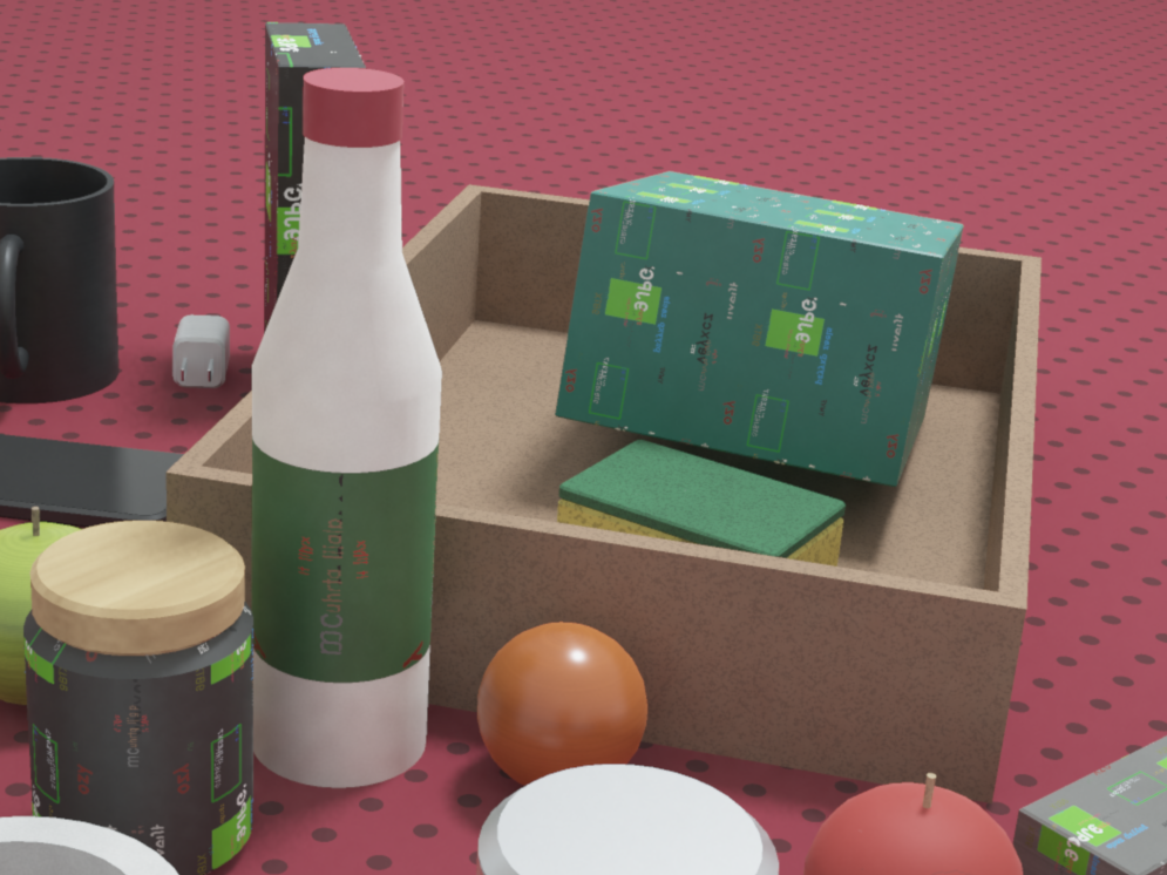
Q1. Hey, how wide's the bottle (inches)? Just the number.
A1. 2.3

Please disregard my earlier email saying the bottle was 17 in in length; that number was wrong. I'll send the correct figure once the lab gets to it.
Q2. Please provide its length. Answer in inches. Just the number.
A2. 9.2

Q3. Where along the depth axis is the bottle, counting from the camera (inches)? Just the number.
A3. 24.4

